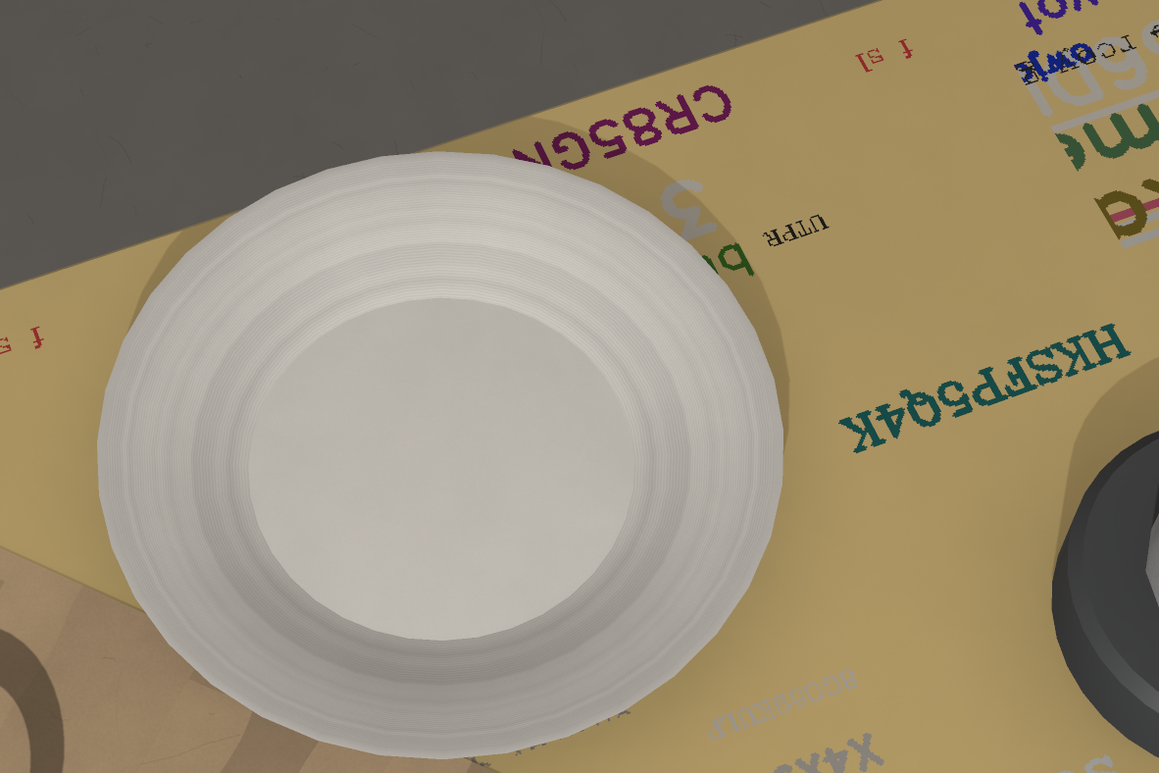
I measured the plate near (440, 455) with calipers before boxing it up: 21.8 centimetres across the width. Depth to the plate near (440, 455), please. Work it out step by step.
Actual size ≈ 21.8 cm (as stated)
Endpoints: (97, 455), (782, 455)
Apparent size = 782 − 97 = 685 px
Focal length ≈ 2690 px
Depth = focal length × actual size / apparent size = 2690 × 21.8 / 685 = 85.6 cm
